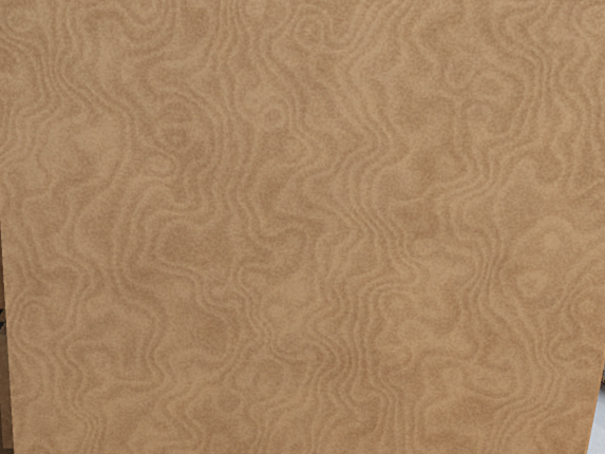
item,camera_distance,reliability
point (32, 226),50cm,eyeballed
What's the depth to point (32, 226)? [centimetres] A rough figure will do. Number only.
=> 44
